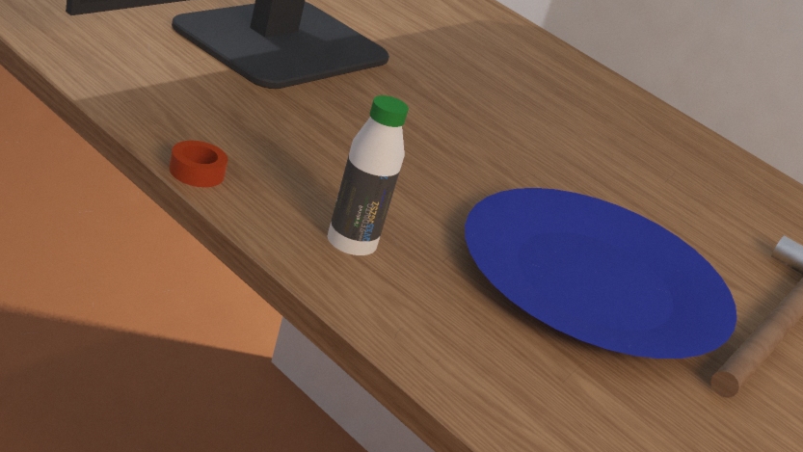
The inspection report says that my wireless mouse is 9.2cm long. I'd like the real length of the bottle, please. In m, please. Roughly 0.143 meters.
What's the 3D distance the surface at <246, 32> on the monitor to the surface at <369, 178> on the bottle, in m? roughly 0.426 meters
